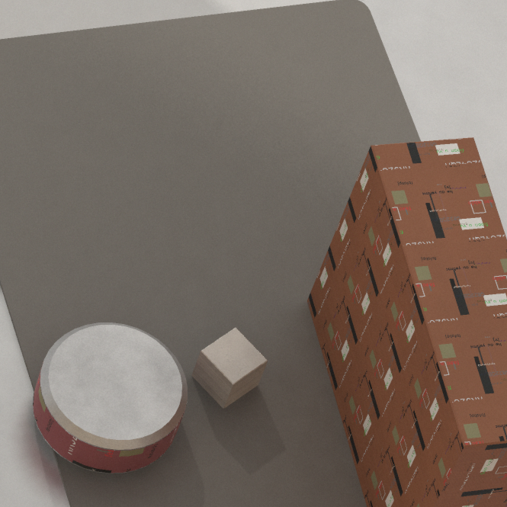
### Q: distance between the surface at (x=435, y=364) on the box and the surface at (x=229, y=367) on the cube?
Around 0.6 feet, point to point.

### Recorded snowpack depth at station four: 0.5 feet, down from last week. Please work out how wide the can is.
Maybe 0.3 feet.

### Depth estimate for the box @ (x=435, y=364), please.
It's about 6.3 feet away.

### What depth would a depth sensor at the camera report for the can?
6.5 feet or so.

